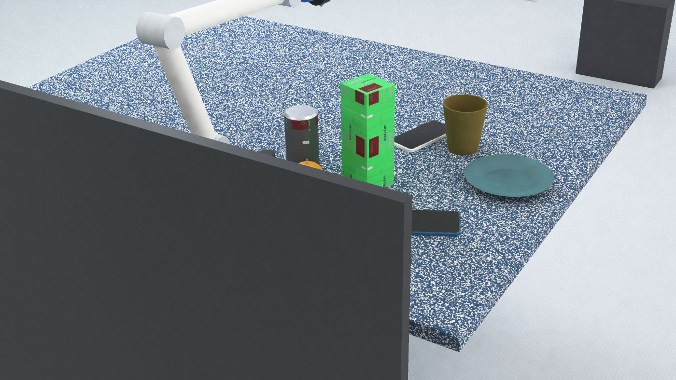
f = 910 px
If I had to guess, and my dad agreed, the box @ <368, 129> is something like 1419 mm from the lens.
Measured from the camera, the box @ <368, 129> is 1649 mm away.
